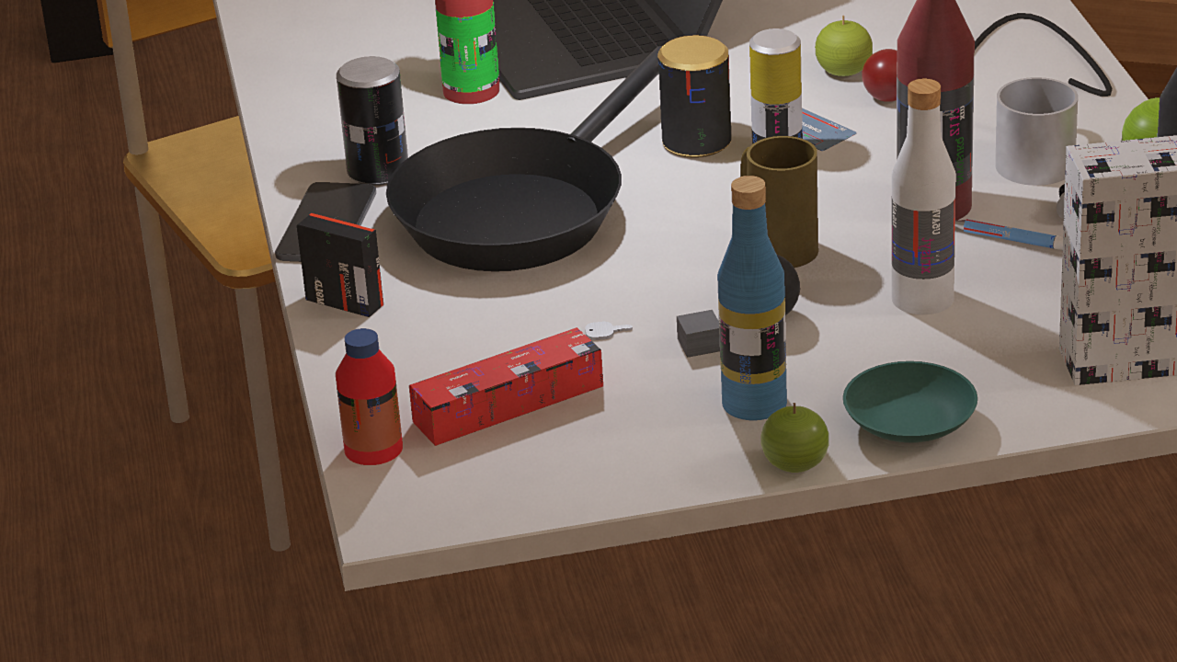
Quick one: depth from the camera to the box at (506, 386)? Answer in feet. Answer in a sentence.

The depth of the box at (506, 386) is 8.9 ft.

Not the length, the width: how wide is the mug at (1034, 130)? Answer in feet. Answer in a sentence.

The width across the mug at (1034, 130) works out to 0.3 ft.

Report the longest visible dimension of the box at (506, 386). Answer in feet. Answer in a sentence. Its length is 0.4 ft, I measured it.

The true length of the box at (506, 386), not its pixel size, is 0.4 ft.

